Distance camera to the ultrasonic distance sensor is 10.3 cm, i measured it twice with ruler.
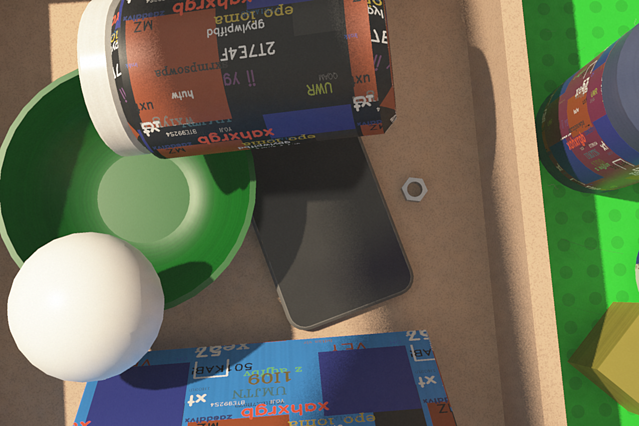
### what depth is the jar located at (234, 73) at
Around 30.1 cm.

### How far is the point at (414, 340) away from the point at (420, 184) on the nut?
About 9 cm.

